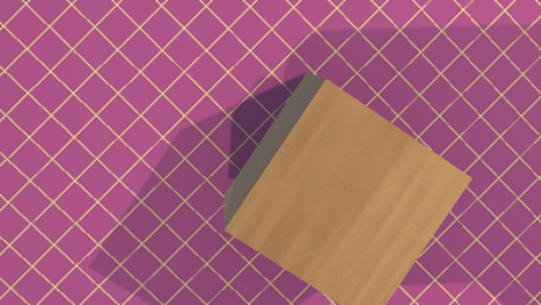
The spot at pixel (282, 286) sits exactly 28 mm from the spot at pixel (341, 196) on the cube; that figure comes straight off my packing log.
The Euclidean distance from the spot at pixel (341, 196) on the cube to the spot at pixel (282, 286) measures 28 mm.
